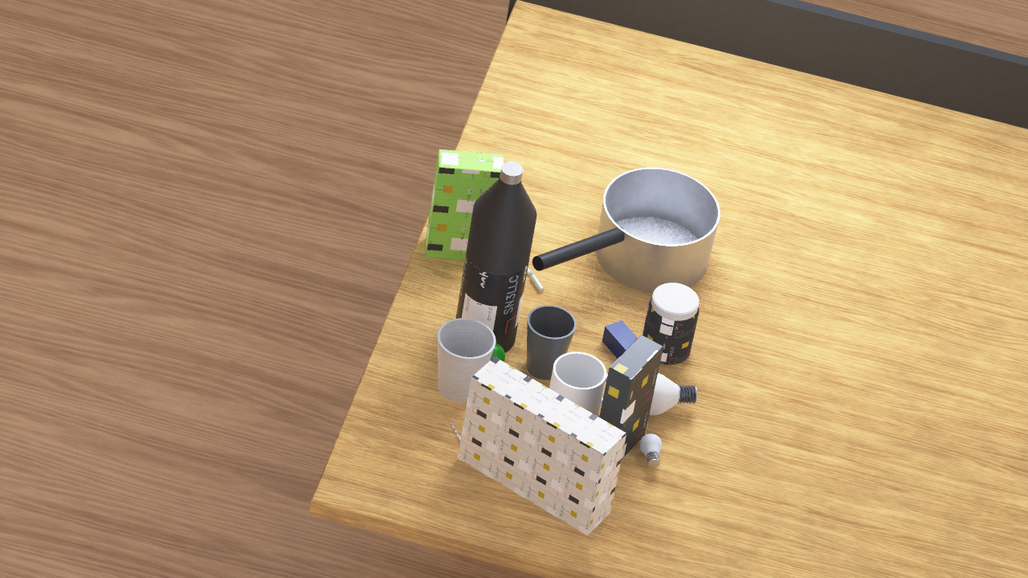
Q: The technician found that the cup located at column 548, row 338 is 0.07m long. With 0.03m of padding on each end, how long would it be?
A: 0.13m
